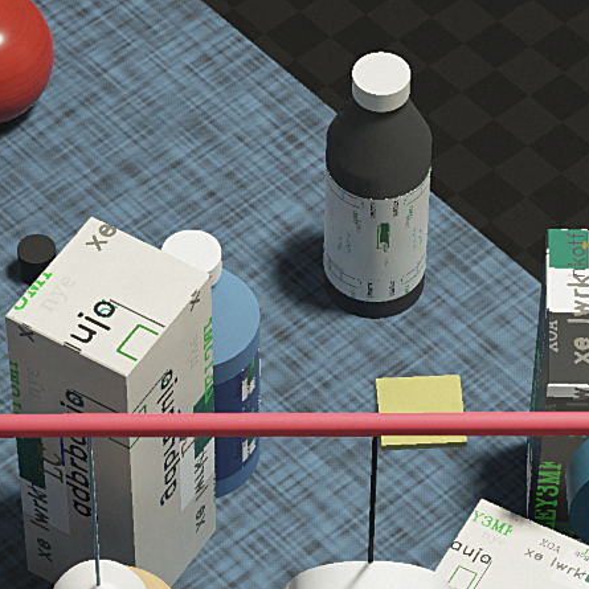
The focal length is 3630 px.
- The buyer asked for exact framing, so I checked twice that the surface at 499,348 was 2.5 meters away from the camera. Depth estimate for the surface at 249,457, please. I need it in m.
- 2.41 meters
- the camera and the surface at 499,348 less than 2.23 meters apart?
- No
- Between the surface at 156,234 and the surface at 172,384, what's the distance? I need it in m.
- 0.36 meters
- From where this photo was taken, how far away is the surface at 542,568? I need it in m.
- 2.26 meters
